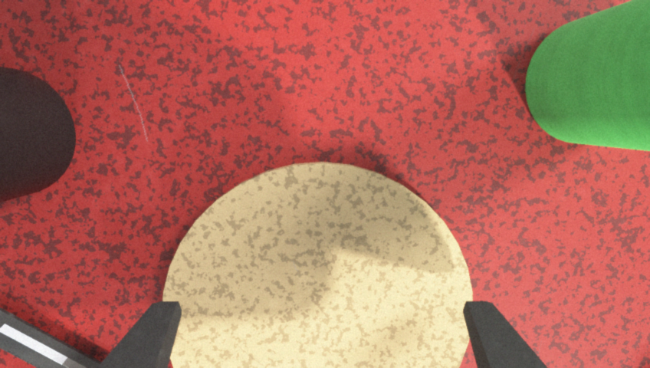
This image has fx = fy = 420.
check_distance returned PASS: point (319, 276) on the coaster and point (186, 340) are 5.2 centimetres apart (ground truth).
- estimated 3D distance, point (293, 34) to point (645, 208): 14.1 centimetres.
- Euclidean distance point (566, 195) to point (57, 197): 17.8 centimetres.
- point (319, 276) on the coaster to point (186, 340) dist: 5.2 centimetres.
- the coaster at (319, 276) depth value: 14.7 centimetres.
